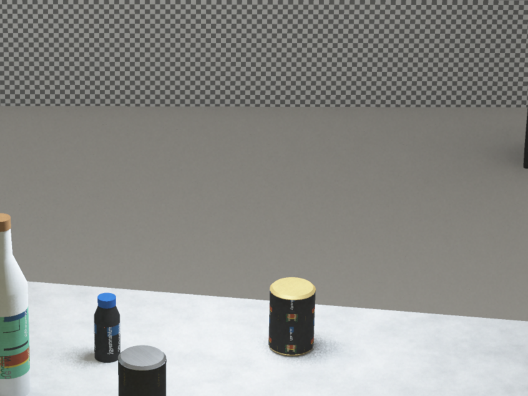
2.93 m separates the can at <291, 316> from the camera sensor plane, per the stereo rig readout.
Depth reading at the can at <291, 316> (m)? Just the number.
2.93

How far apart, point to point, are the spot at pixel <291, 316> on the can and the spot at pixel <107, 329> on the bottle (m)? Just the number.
0.25

